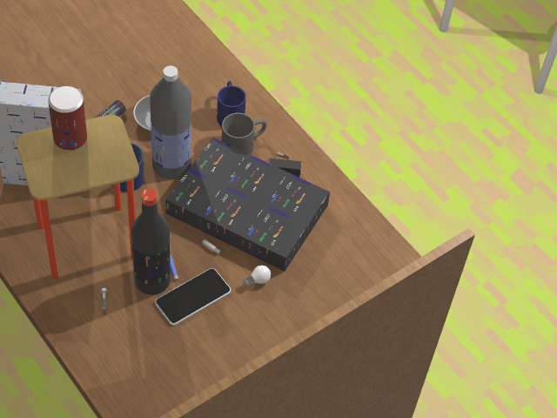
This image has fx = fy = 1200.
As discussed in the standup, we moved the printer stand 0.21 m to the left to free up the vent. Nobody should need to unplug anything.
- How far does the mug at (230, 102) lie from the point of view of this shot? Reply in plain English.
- About 2.81 m from the camera.
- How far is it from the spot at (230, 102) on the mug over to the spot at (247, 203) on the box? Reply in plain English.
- I get 0.32 m.
